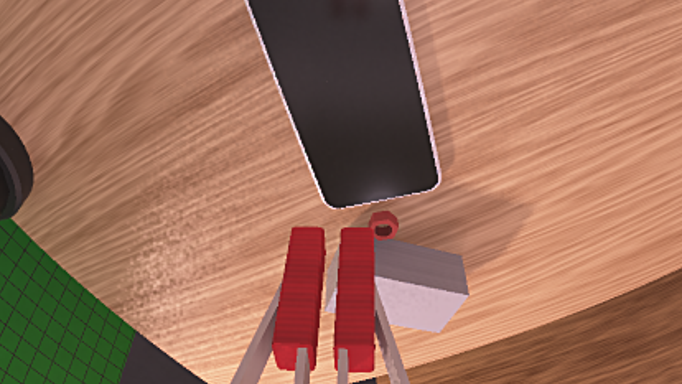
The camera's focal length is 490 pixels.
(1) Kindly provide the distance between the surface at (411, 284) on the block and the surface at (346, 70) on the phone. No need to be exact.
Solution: 13 centimetres
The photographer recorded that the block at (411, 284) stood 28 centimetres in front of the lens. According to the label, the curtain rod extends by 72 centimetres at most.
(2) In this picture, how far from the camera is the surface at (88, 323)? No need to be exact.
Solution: 62 centimetres
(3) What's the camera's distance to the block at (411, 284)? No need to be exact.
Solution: 28 centimetres
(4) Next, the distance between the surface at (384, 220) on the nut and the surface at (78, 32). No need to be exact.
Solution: 20 centimetres
